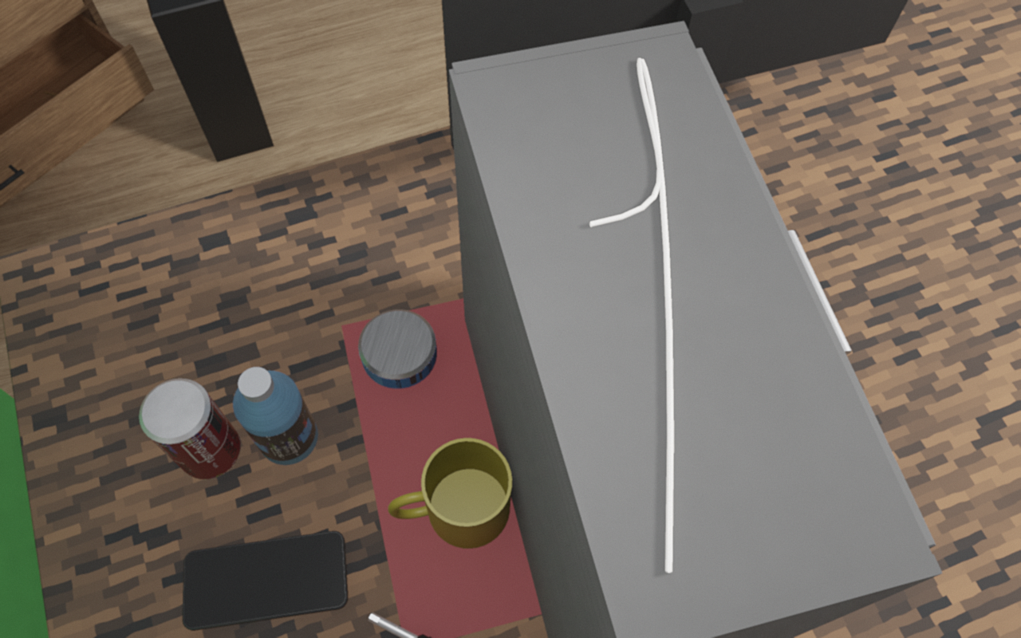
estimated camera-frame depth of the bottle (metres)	0.83
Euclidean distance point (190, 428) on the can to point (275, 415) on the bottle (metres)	0.08
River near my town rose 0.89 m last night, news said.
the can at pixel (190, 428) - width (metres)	0.06
